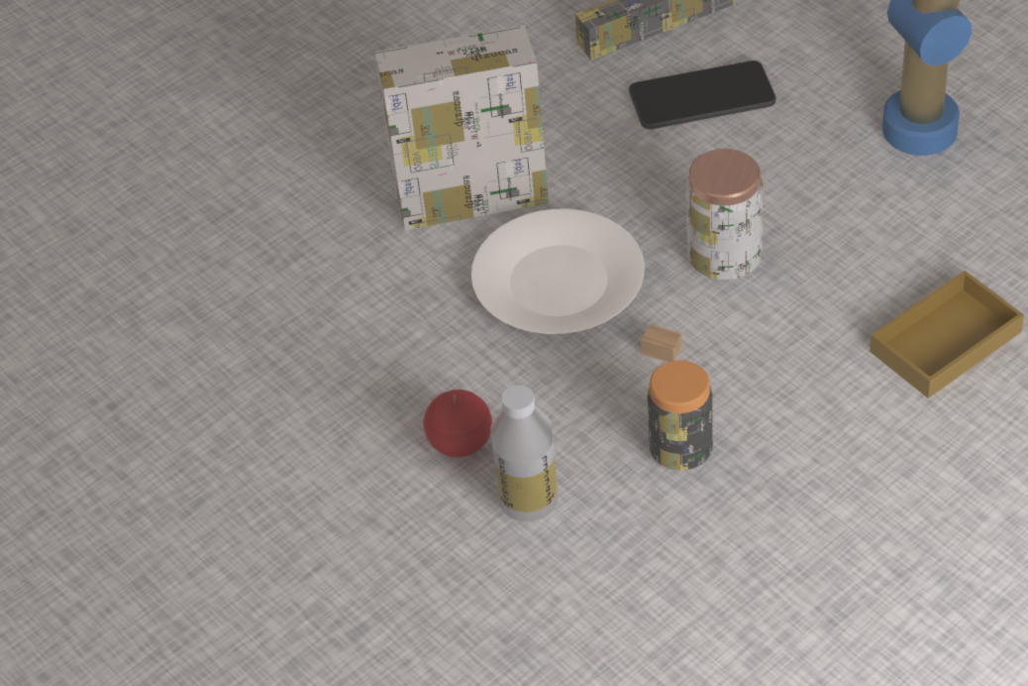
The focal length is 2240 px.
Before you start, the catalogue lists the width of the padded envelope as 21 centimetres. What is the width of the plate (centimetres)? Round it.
Approximately 18 centimetres.
